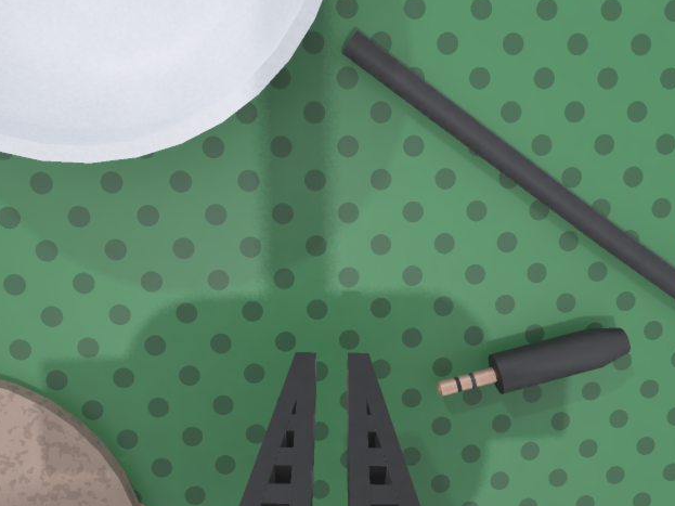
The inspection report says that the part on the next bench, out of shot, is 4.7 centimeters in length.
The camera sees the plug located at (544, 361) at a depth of 14 centimeters.
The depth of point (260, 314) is 14 centimeters.
